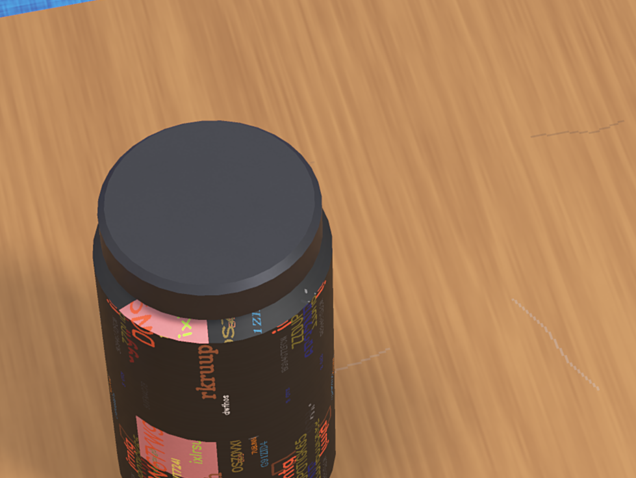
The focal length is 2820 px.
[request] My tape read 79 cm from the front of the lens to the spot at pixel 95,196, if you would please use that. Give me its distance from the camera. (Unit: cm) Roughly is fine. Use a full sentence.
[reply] The z-distance from the camera to the spot at pixel 95,196 is 79 cm.
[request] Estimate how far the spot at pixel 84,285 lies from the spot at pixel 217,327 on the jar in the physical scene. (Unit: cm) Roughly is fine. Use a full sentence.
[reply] Going straight from the spot at pixel 217,327 on the jar to the spot at pixel 84,285 covers 13 cm.
